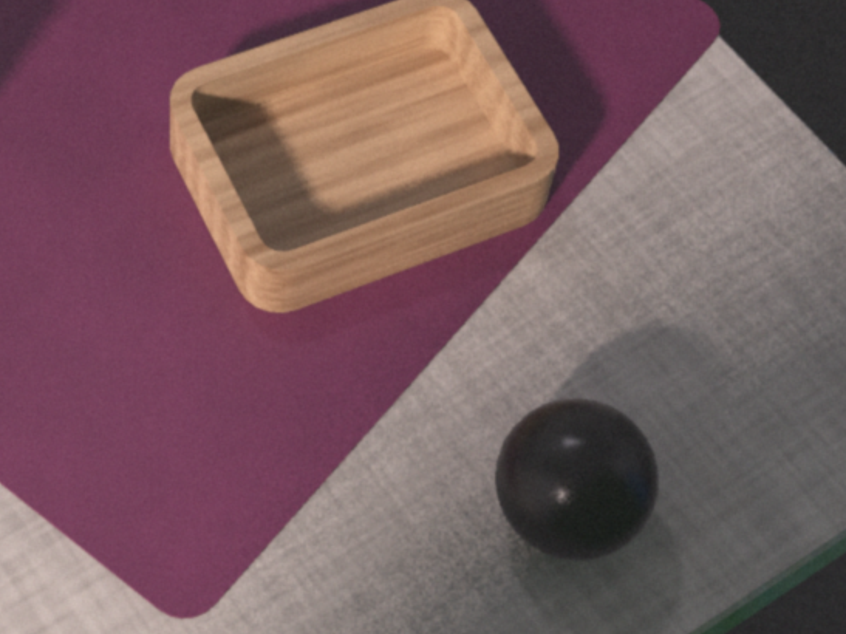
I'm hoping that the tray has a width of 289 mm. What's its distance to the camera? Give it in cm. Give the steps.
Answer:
True size ≈ 13.1 cm
Edges: (199, 206), (522, 86)
Size in pixels = √((522 − 199)² + (206 − 86)²) = 345 px
Focal length ≈ 2090 px
Distance from the camera = focal length × true size / size in pixels = 2090 × 13.1 / 345 = 79.4 cm
